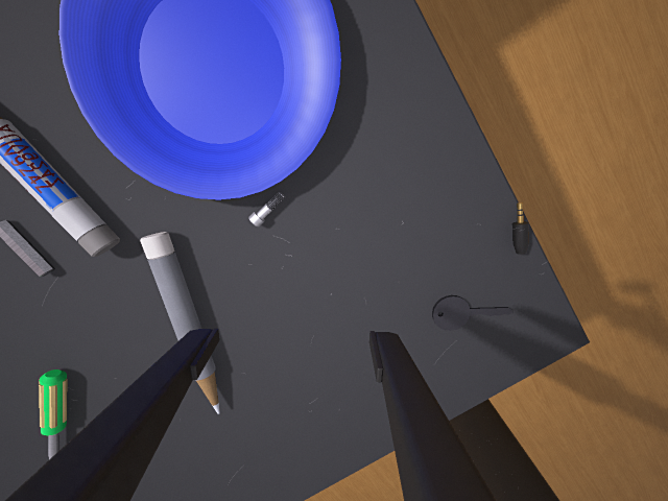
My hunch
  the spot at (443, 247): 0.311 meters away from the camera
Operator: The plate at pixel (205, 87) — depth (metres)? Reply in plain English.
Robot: Measured from the camera, the plate at pixel (205, 87) is 0.187 meters away.
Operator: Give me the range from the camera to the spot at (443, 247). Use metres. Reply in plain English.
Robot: The depth of the spot at (443, 247) is 0.222 meters.
